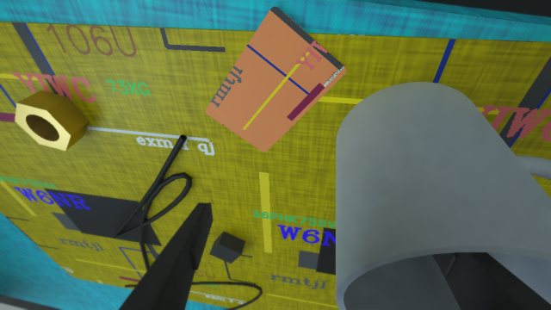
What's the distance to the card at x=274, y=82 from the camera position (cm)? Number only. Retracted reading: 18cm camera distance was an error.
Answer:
16.2
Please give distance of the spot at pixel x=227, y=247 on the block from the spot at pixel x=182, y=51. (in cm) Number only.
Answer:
19.7
